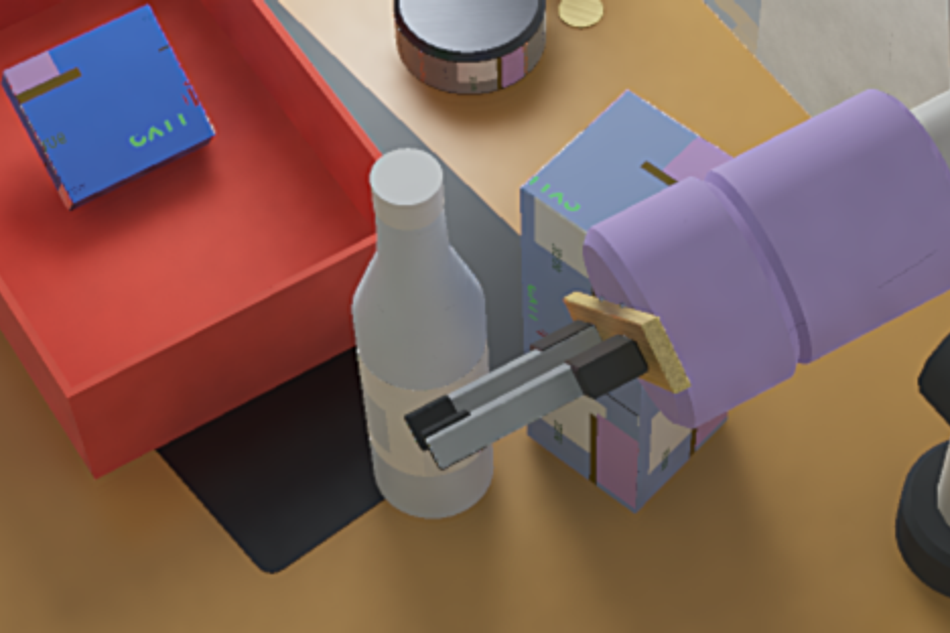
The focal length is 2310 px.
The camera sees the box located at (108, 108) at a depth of 123 centimeters.
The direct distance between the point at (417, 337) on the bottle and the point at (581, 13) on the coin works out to 37 centimeters.
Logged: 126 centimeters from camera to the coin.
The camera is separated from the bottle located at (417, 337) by 98 centimeters.
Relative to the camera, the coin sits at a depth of 126 centimeters.
